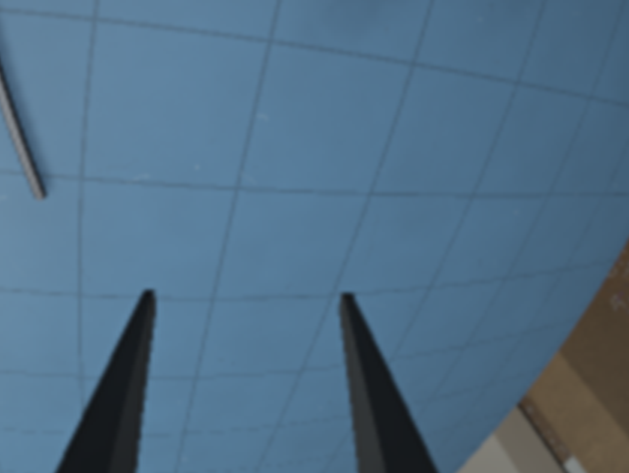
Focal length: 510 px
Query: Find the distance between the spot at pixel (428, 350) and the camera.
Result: Relative to the camera, the spot at pixel (428, 350) sits at a depth of 31.2 cm.
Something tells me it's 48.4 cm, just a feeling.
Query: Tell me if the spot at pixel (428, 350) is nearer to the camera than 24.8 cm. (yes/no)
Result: no
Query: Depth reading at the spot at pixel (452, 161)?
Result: Along the camera's viewing axis, the spot at pixel (452, 161) is 22.1 cm out.
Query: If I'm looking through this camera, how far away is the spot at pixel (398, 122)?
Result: The camera sees the spot at pixel (398, 122) at a depth of 19.7 cm.
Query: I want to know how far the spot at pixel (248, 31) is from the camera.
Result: The camera depth at the spot at pixel (248, 31) is 15.4 cm.
